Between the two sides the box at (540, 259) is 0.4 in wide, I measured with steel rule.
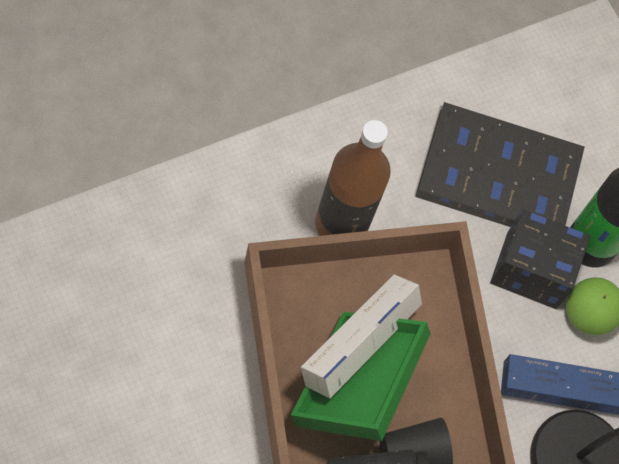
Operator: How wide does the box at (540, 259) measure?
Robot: That 0.4 in doesn't fit this picture. I'd estimate 0.4 feet.
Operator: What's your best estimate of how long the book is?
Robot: 0.7 feet
